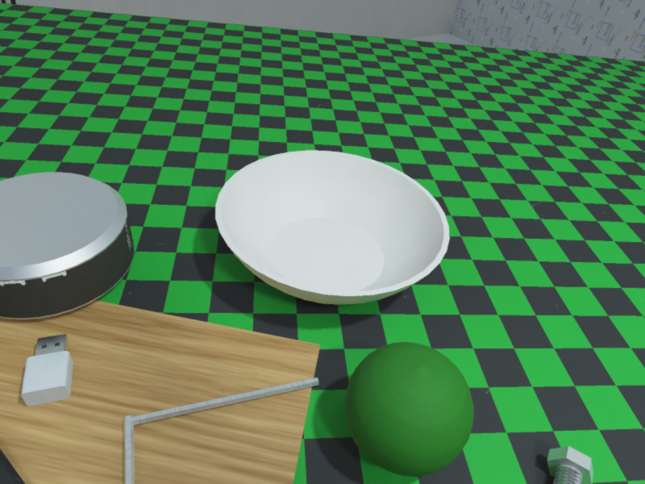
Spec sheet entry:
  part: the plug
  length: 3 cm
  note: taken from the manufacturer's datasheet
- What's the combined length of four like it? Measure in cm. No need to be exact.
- Going by the figure you gave, it's 12 cm.
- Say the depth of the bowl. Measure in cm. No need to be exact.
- The scene depth at the bowl is 30 cm.
